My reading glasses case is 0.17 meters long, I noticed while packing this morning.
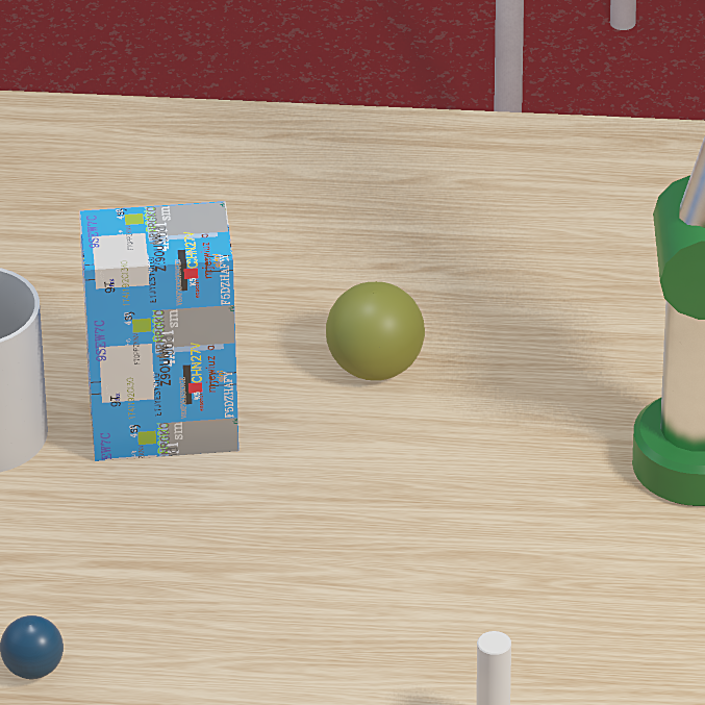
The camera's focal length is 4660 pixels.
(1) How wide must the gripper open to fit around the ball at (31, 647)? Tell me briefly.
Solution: Looks like 0.04 meters.
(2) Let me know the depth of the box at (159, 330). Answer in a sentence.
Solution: It's about 3.01 meters away.
